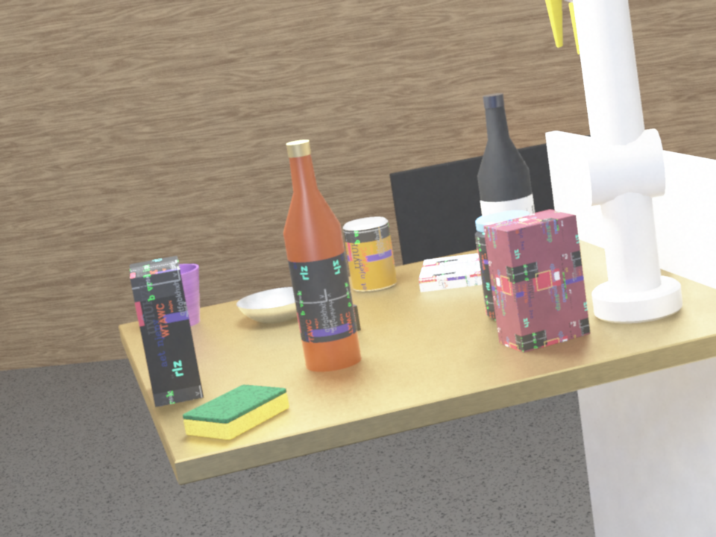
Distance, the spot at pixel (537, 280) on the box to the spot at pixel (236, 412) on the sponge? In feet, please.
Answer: 1.4ft
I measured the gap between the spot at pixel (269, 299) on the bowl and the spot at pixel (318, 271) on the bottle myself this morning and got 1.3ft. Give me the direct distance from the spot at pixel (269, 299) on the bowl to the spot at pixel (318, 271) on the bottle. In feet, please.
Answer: 1.3ft
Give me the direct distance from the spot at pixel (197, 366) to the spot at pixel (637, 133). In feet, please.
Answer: 2.1ft
